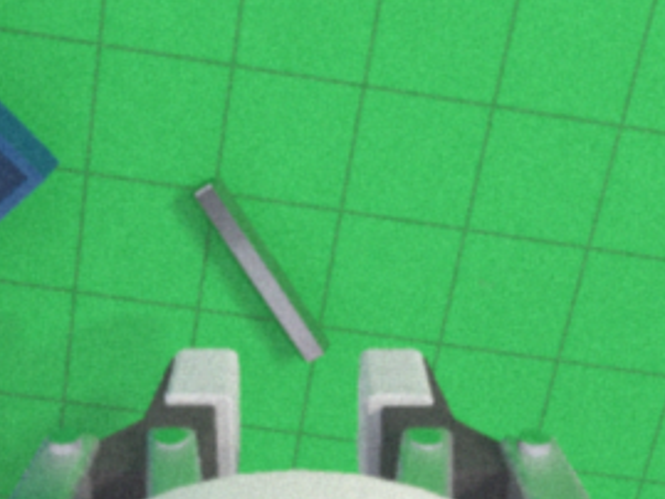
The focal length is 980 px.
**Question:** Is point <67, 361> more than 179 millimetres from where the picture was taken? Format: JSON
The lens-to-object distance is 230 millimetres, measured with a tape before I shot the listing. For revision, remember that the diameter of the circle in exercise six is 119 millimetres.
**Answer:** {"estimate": true}

